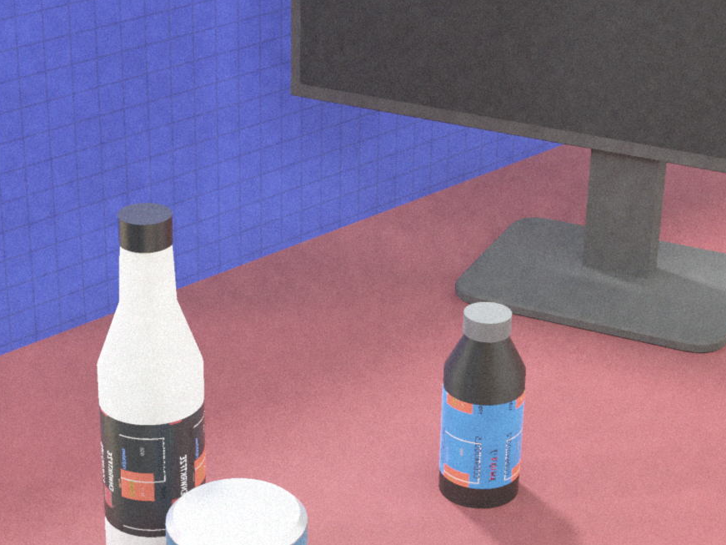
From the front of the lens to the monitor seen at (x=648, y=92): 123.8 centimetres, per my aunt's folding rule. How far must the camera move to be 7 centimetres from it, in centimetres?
116.8

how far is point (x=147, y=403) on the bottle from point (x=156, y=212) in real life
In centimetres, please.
9.7

